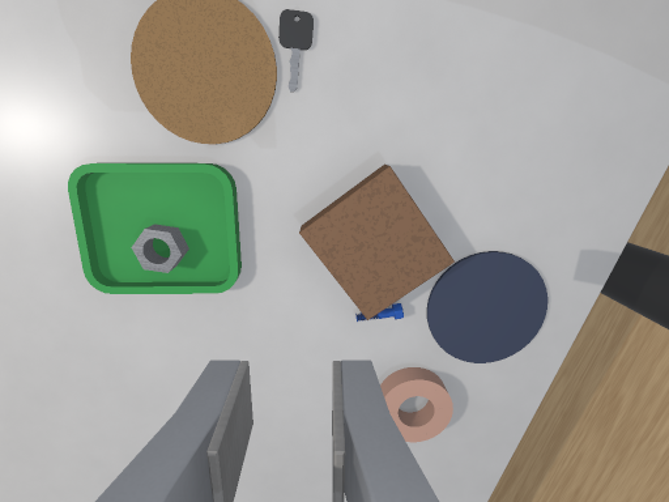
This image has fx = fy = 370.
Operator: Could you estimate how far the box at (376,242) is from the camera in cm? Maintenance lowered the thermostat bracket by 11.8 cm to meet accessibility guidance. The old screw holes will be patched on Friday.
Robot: 27.5 cm
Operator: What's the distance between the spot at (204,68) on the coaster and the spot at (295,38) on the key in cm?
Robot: 6.7 cm
